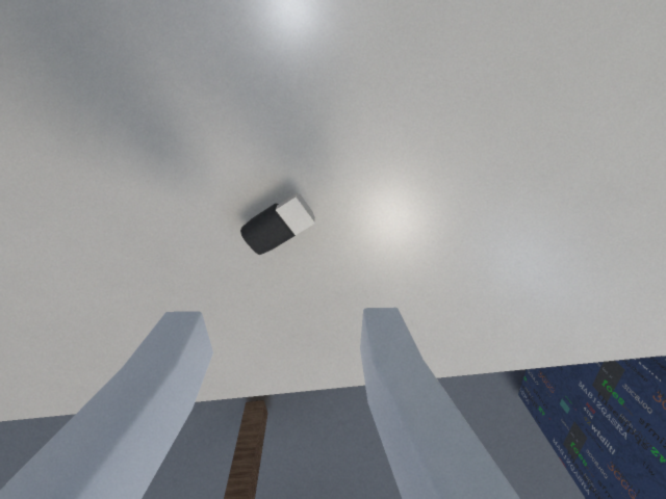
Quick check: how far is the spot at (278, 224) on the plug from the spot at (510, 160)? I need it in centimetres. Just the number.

10.8

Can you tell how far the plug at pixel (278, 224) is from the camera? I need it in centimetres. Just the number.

13

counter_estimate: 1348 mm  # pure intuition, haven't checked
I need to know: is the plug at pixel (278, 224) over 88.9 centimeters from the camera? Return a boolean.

false

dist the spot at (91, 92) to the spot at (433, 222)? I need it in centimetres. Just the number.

15.4

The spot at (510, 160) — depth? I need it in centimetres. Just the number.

13.6

